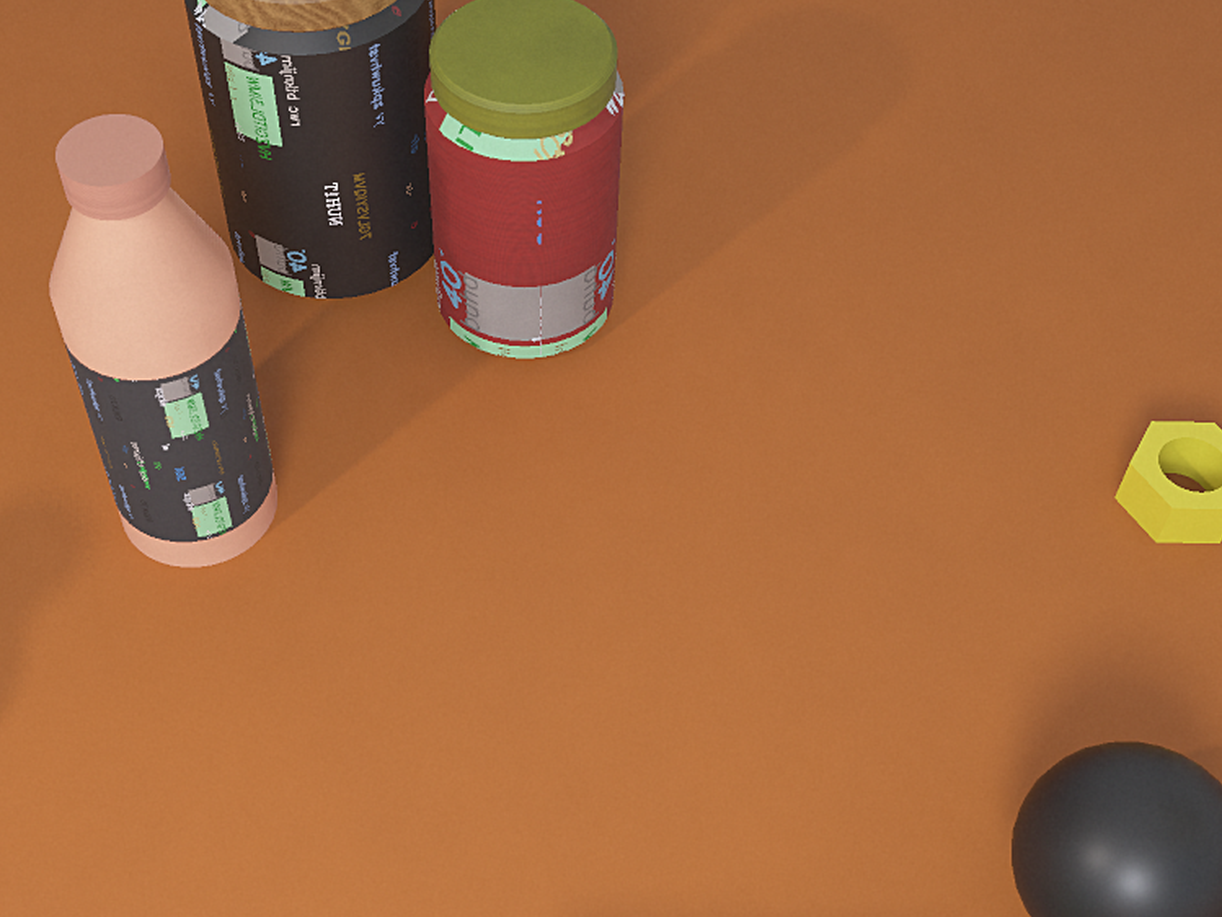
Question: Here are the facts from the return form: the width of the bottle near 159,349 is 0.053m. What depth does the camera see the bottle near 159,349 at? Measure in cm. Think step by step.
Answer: Real span ≈ 5.3 cm (your figure)
Opposite edges: (71, 366), (241, 313)
Apparent span = √((241 − 71)² + (366 − 313)²) = 178 px
Focal length ≈ 1750 px
Distance from the camera = focal length × real span ÷ apparent span = 1750 × 5.3 ÷ 178 = 52.1 cm
